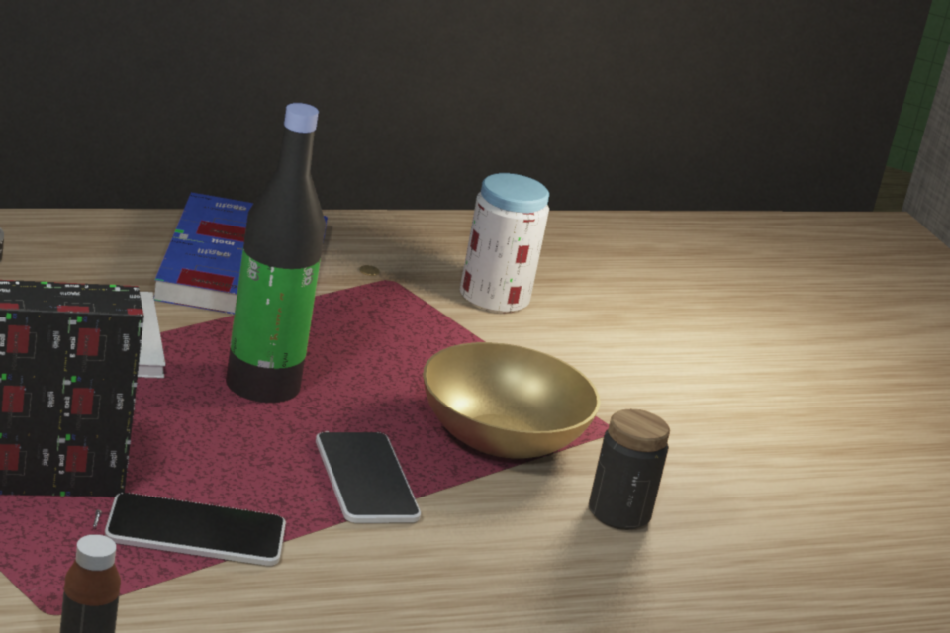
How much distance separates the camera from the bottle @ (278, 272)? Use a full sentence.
The distance from the camera to the bottle @ (278, 272) is 6.6 feet.
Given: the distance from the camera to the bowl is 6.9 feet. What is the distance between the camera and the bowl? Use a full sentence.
The camera is separated from the bowl by 6.9 feet.
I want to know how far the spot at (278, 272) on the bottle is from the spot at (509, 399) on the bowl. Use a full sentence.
The Euclidean distance from the spot at (278, 272) on the bottle to the spot at (509, 399) on the bowl measures 0.9 feet.
